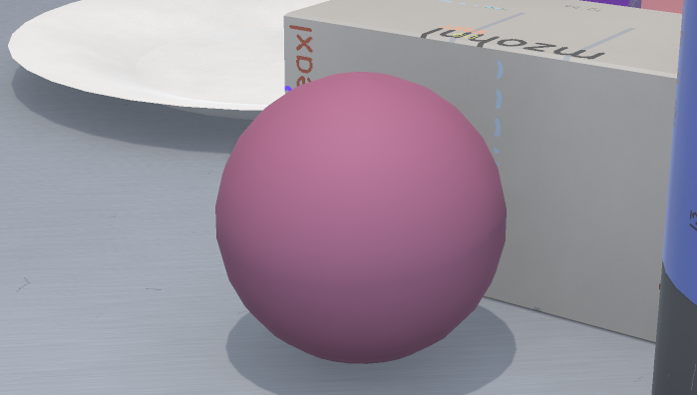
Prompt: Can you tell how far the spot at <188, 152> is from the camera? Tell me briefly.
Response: 488 mm.

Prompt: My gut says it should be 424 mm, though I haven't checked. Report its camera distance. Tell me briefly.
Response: 488 mm or so.

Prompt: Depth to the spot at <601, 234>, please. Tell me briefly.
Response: The depth is 347 mm.

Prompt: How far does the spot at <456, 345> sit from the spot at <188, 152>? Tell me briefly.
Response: Roughly 170 mm.

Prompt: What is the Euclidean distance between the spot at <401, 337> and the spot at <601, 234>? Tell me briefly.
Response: Close to 63 mm.

